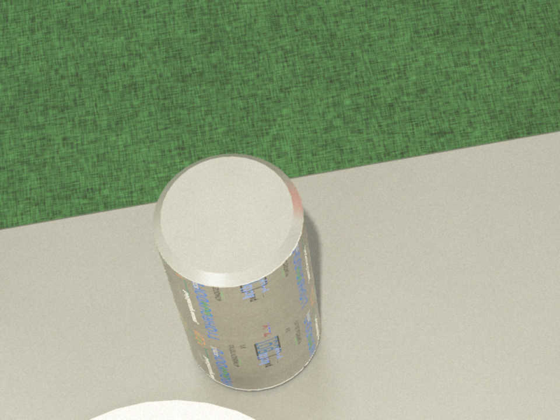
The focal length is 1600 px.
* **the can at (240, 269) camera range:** 681 millimetres.
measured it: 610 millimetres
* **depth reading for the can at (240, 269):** 610 millimetres.
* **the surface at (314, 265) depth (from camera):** 731 millimetres.
